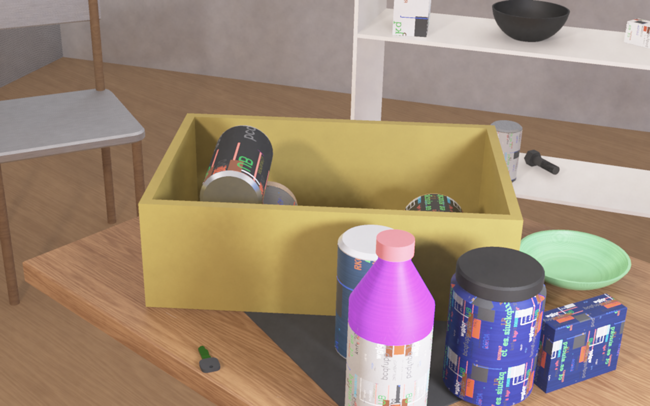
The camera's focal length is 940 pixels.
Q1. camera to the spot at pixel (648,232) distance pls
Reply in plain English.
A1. I'd estimate 312.2 cm.

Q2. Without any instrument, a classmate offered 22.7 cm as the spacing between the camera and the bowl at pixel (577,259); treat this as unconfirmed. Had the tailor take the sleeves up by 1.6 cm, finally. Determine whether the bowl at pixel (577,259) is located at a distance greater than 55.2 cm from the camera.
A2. yep

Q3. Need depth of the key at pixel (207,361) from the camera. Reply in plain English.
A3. About 89.7 cm.

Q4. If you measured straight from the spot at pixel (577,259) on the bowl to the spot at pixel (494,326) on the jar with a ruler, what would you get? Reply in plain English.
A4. About 33.1 cm.

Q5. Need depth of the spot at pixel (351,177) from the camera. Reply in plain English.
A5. The spot at pixel (351,177) sits about 118.1 cm away.

